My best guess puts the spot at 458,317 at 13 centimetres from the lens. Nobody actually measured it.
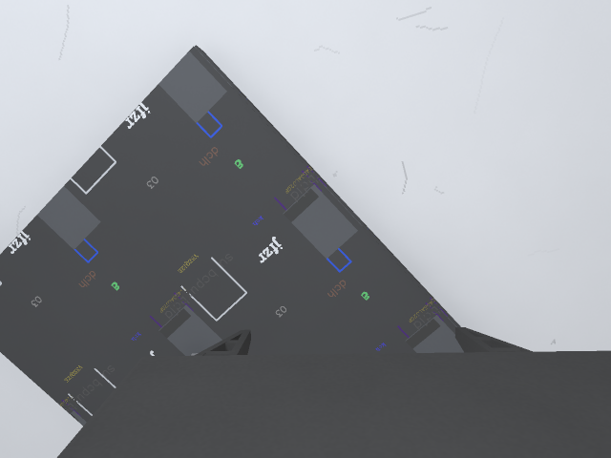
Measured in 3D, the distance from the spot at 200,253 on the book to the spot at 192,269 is 0.8 centimetres.
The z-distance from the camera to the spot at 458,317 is 19.5 centimetres.
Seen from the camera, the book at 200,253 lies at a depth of 18.2 centimetres.
